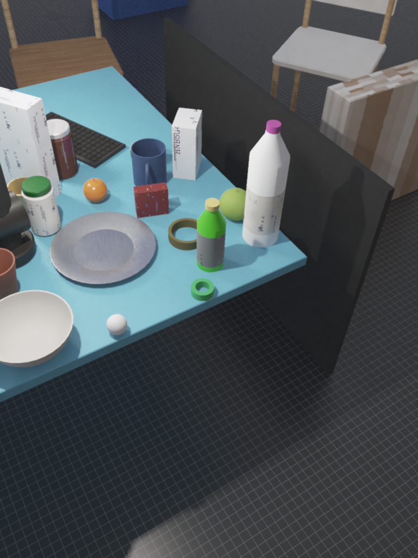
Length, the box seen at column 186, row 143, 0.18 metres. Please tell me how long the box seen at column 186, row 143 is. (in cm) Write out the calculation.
Actual span = 18.0 cm (given)
There's nothing to calculate: the length is 18.0 cm.
